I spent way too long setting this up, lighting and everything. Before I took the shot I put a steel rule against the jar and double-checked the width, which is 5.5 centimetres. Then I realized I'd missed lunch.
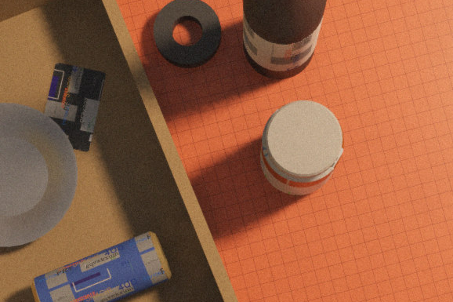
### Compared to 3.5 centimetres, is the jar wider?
yep

